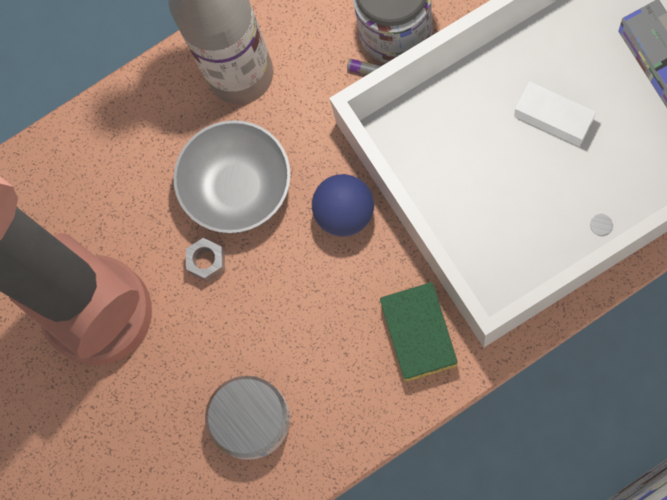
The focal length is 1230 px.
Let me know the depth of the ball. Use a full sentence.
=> Relative to the camera, the ball sits at a depth of 1.27m.
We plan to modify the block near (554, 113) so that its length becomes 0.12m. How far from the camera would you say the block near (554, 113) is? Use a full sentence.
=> The block near (554, 113) sits 1.32m from the camera.
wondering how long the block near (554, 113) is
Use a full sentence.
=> The span of the block near (554, 113) along its longest direction is 0.08m.
